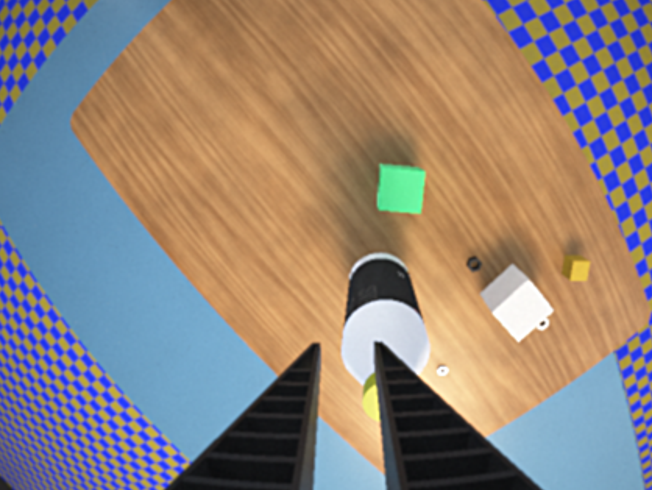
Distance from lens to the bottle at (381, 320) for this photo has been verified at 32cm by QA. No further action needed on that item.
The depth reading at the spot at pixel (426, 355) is 32.5cm.
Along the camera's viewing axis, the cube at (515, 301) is 42.5cm out.
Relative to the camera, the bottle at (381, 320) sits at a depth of 32cm.
